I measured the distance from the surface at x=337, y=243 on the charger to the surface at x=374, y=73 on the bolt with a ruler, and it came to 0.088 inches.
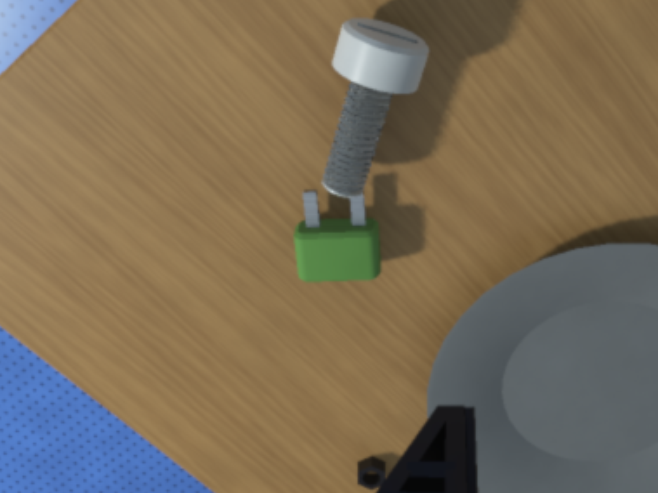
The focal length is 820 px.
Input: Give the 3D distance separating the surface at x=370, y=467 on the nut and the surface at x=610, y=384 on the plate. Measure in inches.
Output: 5.6 inches
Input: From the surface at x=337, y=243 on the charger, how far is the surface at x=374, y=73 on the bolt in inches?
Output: About 3.7 inches, going by the photo. Is 0.088 inches a typo?
